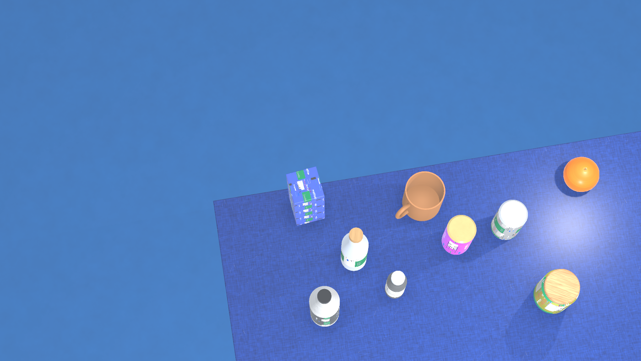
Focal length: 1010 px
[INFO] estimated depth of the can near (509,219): 227 cm
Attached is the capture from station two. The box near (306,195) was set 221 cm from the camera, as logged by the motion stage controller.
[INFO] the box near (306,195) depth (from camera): 221 cm
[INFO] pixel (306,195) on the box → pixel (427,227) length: 34 cm
